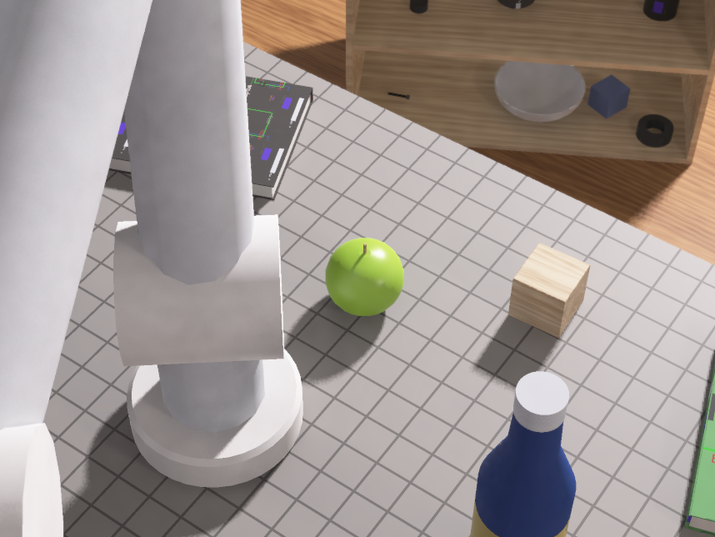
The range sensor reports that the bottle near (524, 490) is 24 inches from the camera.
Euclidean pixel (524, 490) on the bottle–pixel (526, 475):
0.3 inches
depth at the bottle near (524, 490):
24 inches
